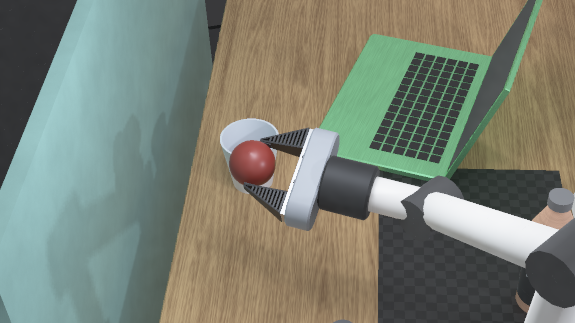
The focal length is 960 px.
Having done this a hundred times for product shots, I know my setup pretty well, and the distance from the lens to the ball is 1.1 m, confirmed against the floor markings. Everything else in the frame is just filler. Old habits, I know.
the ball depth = 1.1 m
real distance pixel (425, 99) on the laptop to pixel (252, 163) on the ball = 0.499 m
